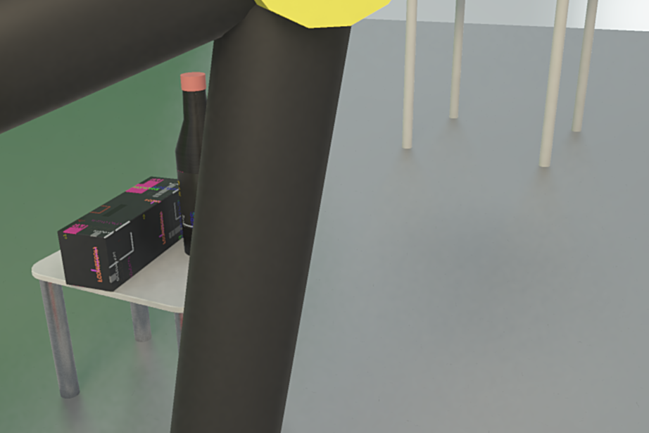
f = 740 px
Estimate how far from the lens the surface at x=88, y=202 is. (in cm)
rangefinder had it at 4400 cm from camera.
That 4400 cm doesn't fit this picture. I'd estimate 170.8 cm.
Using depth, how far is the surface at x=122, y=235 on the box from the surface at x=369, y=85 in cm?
213.2 cm
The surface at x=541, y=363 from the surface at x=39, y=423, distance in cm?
69.6 cm
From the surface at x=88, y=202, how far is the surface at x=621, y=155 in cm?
137.8 cm
